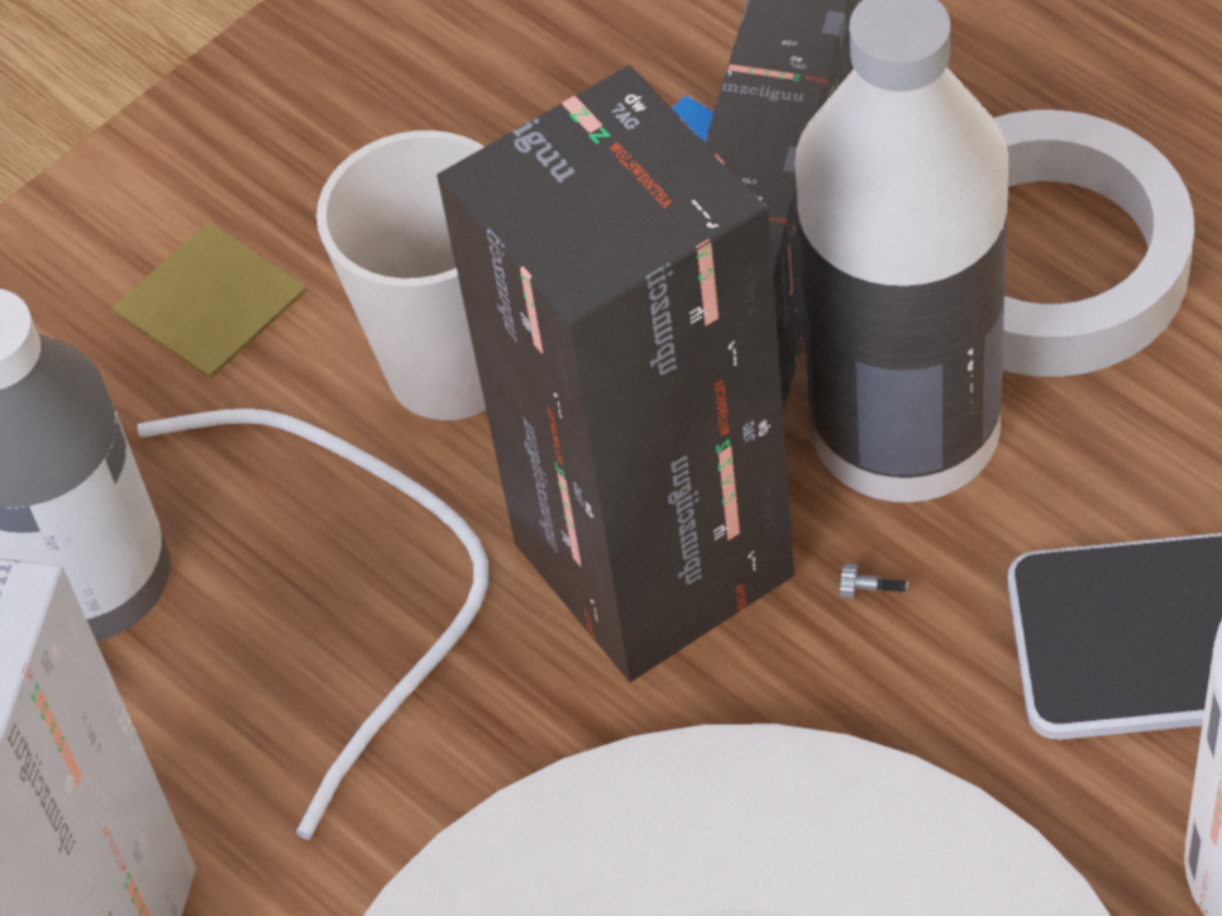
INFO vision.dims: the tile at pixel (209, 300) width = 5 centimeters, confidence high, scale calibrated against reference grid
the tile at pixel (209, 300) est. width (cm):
5
